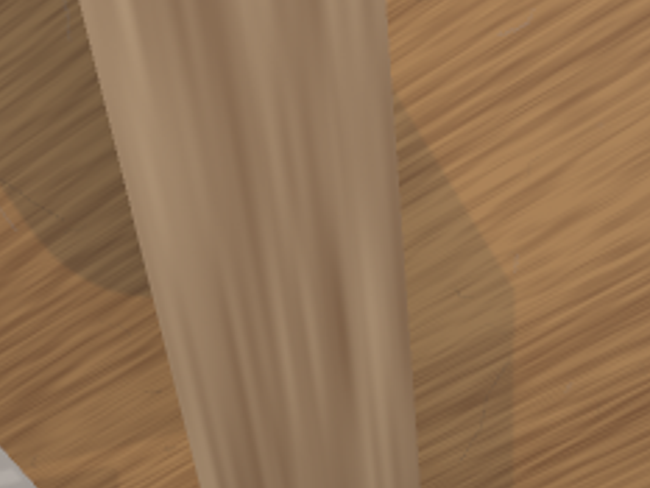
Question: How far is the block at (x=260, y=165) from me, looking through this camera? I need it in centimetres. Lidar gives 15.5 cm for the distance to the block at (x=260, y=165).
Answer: 15.5

